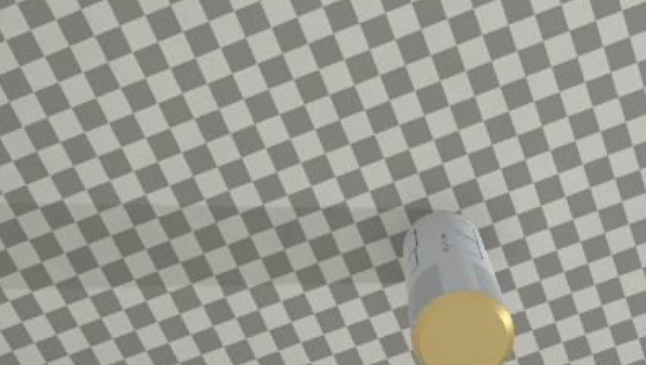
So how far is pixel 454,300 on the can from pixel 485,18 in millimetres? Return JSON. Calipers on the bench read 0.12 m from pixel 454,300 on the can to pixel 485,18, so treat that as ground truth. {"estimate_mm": 120}
